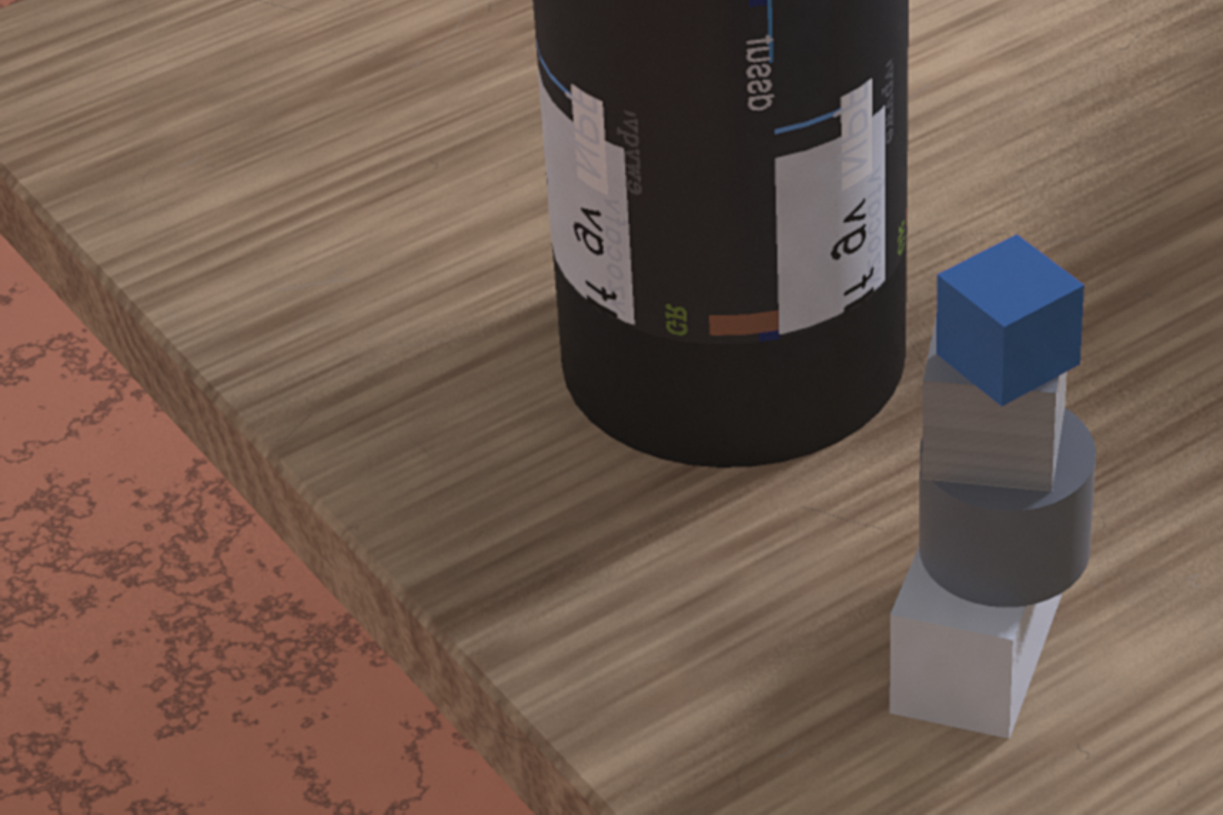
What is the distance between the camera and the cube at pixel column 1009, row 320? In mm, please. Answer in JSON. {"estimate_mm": 698}
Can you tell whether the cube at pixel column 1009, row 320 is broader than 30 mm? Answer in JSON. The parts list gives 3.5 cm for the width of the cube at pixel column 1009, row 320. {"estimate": true}
